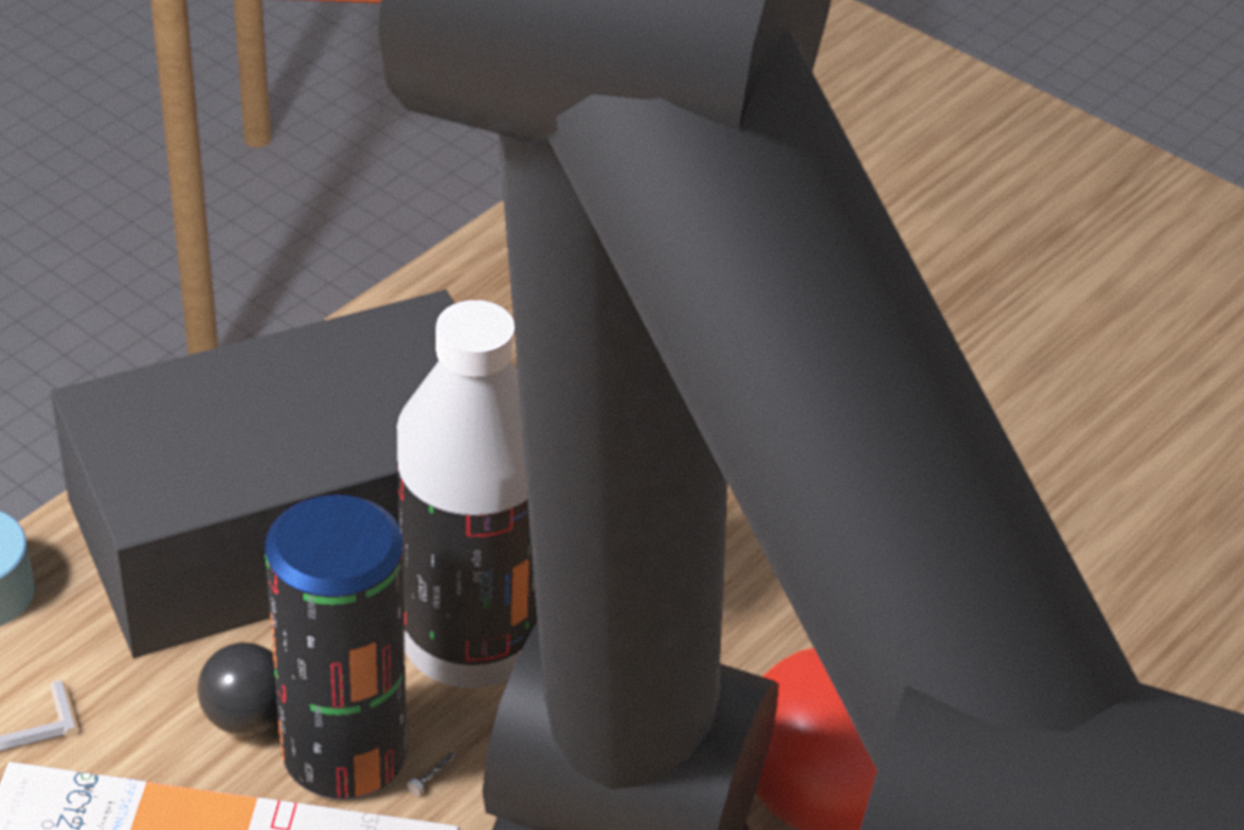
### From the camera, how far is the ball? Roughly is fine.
98 cm.

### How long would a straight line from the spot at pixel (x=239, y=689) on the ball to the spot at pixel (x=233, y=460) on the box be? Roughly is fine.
11 cm.

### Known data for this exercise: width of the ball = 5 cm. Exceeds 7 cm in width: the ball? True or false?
False.

